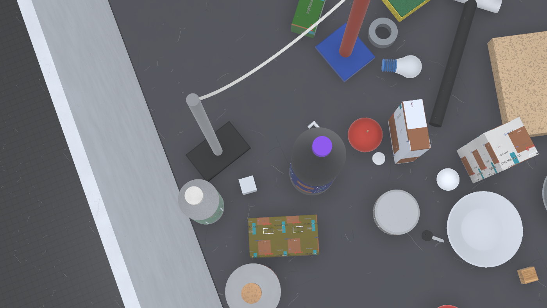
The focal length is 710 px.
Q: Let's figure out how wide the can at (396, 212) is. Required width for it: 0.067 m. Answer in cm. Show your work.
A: Distance ≈ 133.8 cm
Edge pixels: (372, 212), (419, 212)
Span in pixels = 419 - 372 = 47 px
Actual span = distance * span in pixels / focal length = 133.8 * 47 / 710 = 8.9 cm
